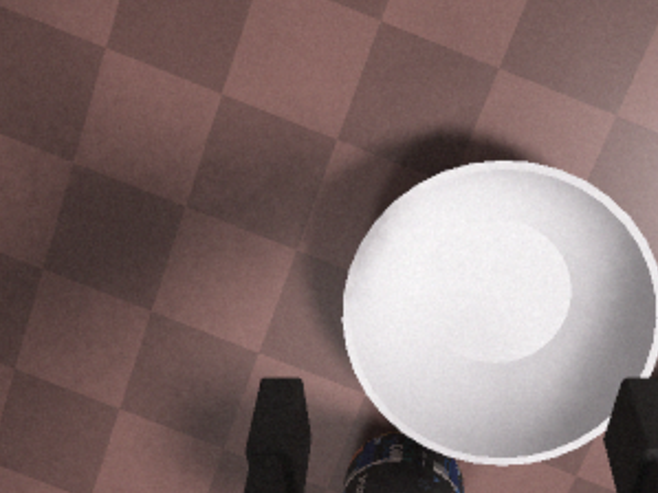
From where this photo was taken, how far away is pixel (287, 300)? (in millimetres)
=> 292
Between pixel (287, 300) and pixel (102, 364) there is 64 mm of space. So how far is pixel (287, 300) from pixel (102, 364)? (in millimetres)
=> 64
